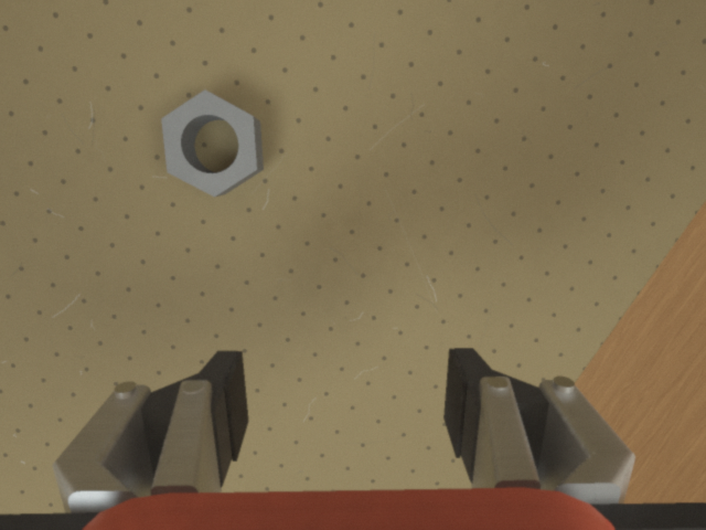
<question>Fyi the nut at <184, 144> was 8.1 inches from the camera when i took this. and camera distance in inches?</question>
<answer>8.1</answer>
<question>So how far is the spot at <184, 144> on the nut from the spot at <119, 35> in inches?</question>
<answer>2.3</answer>
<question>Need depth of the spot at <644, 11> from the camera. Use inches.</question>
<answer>8.6</answer>
